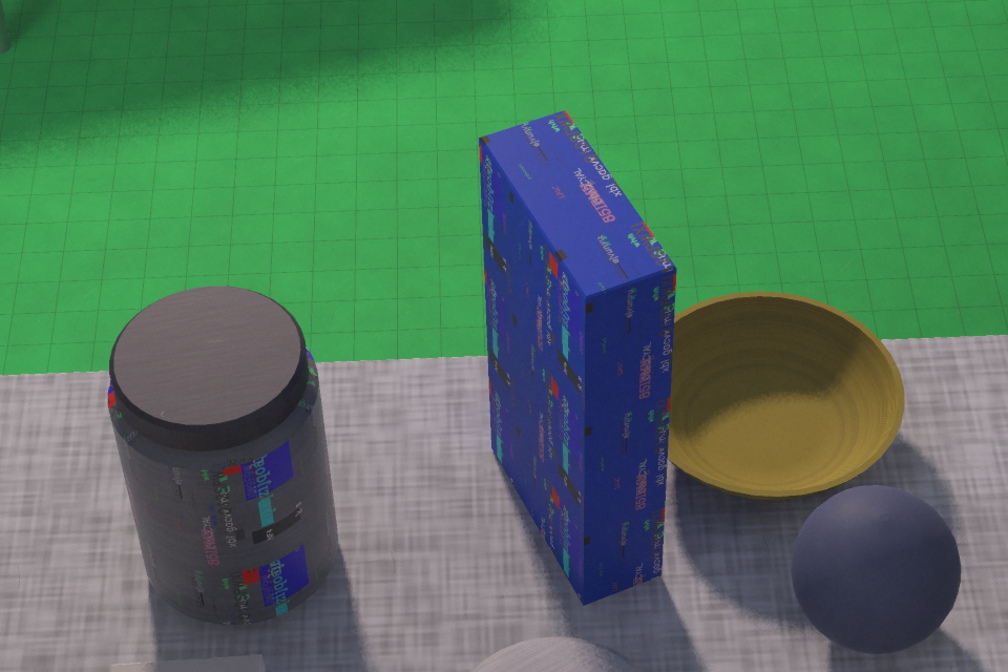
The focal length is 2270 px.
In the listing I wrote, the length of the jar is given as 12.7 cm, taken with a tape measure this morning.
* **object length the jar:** 12.7 cm
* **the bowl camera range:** 90.4 cm
